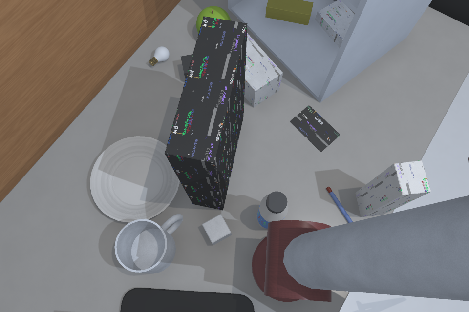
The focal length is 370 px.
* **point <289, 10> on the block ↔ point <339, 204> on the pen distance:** 406 mm
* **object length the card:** 86 mm
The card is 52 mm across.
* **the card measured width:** 52 mm
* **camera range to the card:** 717 mm
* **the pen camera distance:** 661 mm
